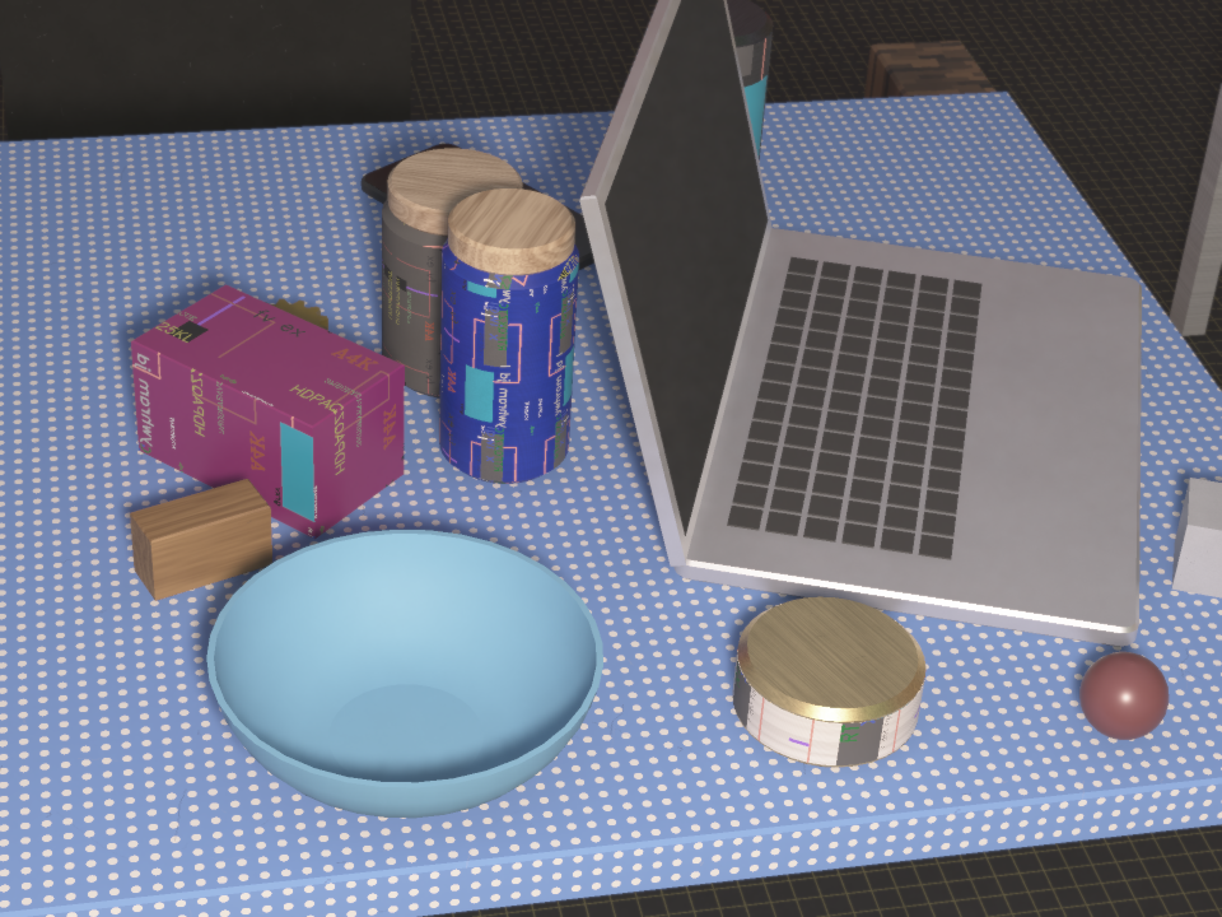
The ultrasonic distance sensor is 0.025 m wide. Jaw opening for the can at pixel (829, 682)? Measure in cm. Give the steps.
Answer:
Depth ≈ 107.7 cm
Opposite edges: (735, 666), (920, 697)
Apparent size = √((920 - 735)² + (697 - 666)²) = 188 px
Focal length ≈ 2420 px
Real size = depth × apparent size / focal length = 107.7 × 188 / 2420 = 8.4 cm
